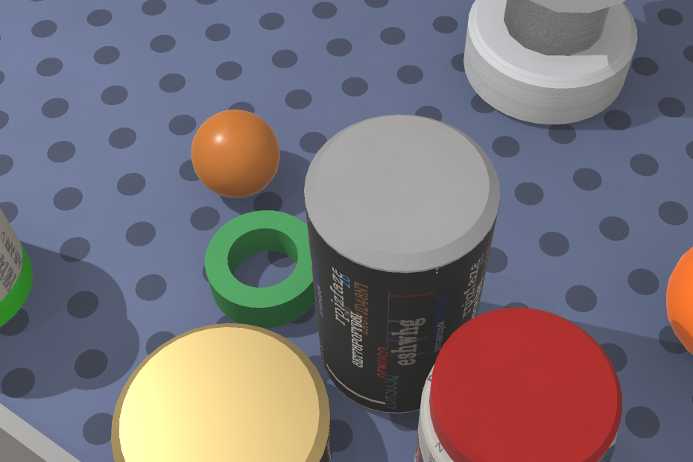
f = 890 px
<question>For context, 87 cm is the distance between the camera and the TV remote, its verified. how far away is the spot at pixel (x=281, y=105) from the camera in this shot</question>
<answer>about 48 cm</answer>
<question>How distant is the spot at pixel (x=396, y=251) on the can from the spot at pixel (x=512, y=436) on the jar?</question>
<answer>about 7 cm</answer>
